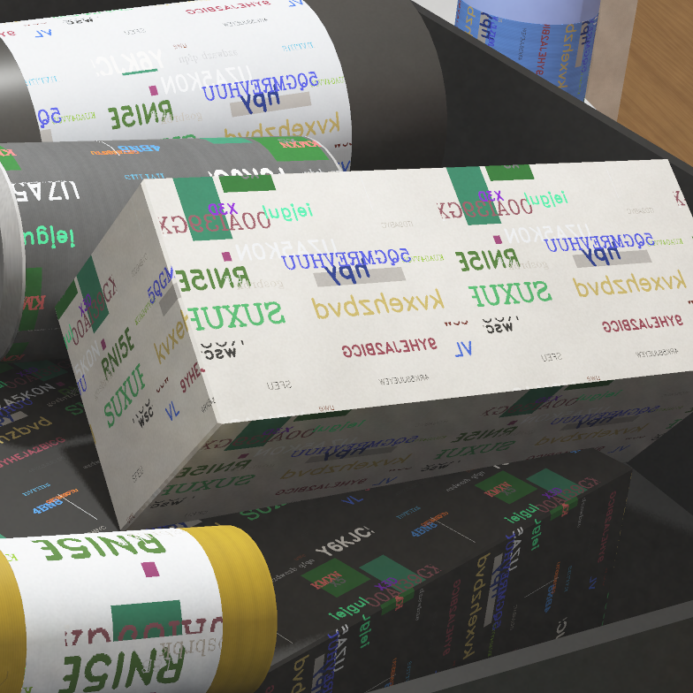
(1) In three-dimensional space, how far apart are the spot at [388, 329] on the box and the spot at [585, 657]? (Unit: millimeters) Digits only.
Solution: 135
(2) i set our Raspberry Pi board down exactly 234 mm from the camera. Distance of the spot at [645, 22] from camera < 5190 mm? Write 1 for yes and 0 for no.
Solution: 1
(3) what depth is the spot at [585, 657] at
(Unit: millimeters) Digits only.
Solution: 443
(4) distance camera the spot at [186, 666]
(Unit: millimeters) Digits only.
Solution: 471
